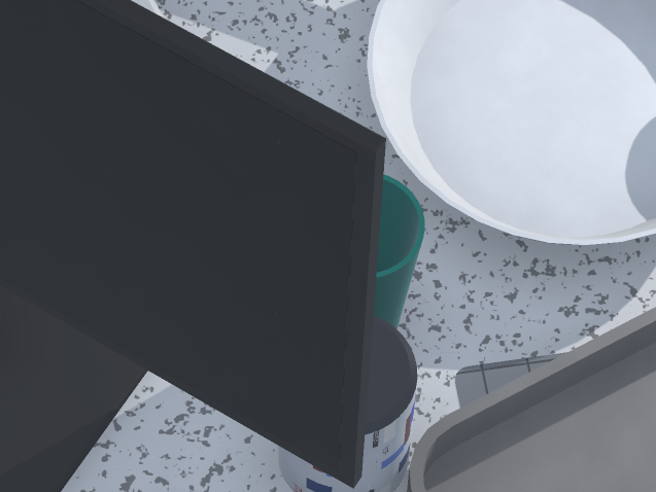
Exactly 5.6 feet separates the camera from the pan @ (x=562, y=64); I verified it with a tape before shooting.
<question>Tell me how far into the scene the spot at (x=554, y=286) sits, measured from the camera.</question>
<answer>Roughly 5.4 feet</answer>
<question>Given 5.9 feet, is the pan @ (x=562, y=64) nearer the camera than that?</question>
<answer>Yes</answer>
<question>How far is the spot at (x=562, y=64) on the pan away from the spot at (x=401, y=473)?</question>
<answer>Roughly 0.9 feet</answer>
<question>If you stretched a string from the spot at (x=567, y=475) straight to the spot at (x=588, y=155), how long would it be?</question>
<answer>Roughly 0.6 feet</answer>
